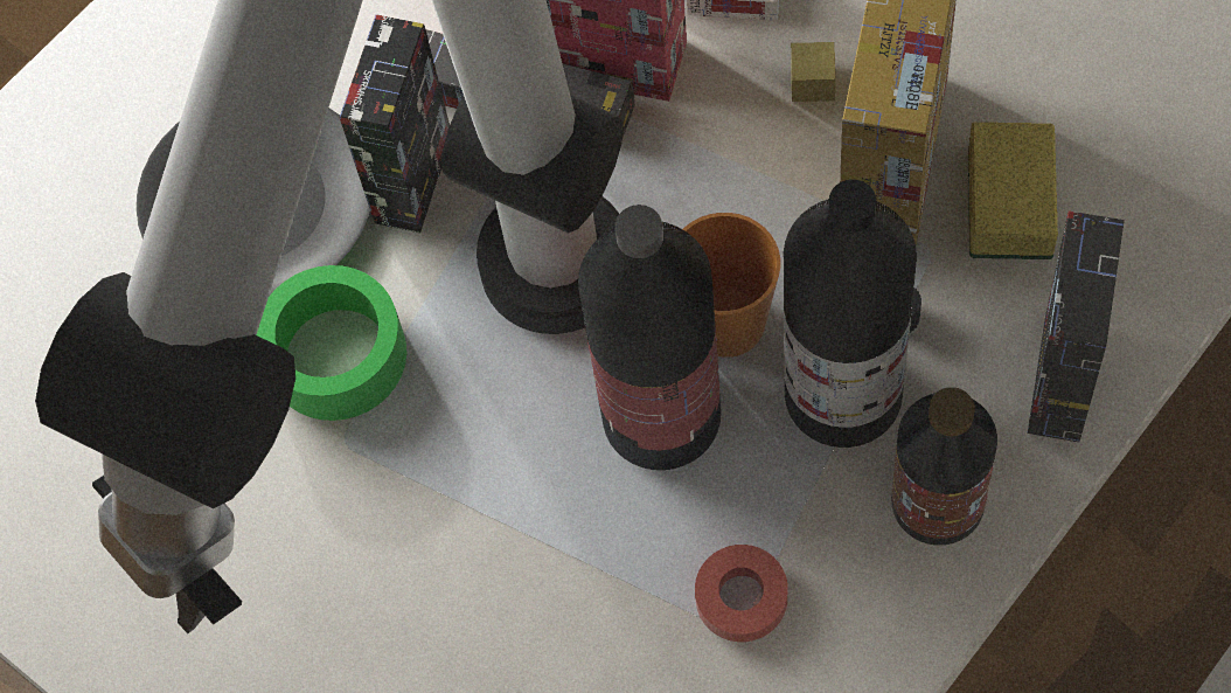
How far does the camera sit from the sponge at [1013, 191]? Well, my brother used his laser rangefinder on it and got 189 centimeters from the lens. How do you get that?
Depth: about 189.0 cm (given)
So the depth is 189.0 cm.
